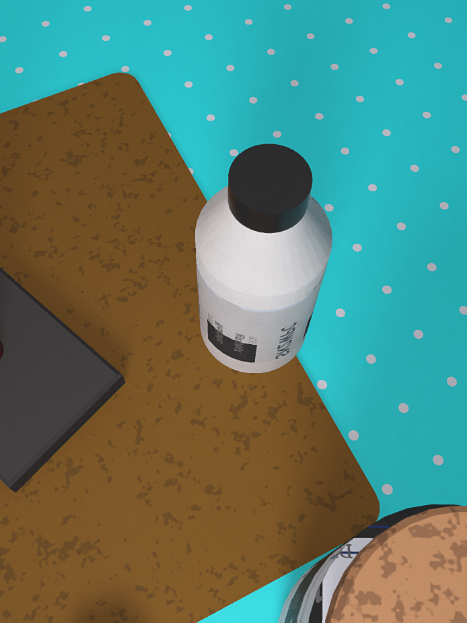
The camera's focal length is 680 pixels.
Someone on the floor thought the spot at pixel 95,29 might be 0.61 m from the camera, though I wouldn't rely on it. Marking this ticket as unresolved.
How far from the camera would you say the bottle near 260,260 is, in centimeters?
Around 25.7 cm.
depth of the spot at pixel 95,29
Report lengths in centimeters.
Roughly 44.6 cm.
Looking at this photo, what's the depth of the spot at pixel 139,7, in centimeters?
Maybe 45.6 cm.
